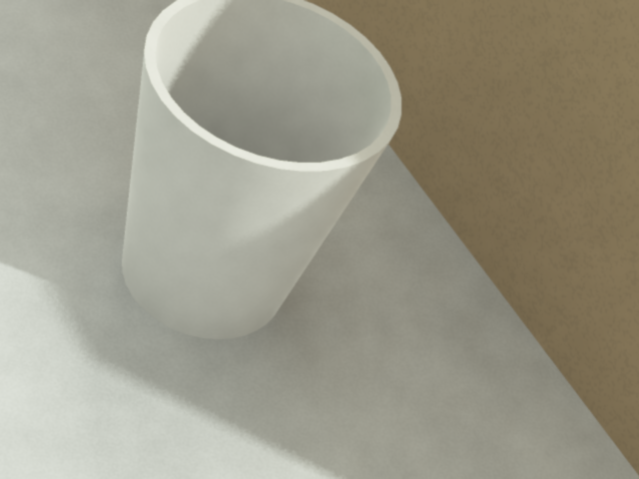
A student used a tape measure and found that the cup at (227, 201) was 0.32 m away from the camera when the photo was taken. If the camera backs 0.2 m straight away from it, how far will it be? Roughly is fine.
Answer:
0.52 m
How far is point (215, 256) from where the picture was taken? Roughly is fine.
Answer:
0.33 m
